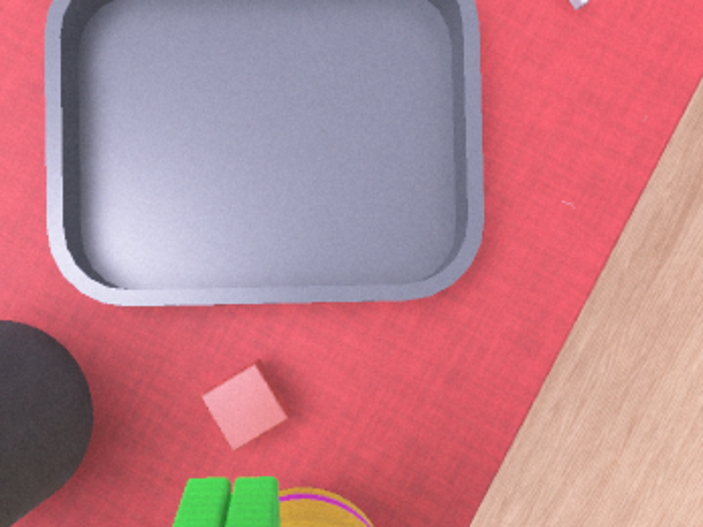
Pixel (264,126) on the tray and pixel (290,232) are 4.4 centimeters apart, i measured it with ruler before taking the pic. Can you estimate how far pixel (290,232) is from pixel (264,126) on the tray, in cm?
Based on your figure, 4.4 centimeters.
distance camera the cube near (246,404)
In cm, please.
It's 23.4 centimeters away.
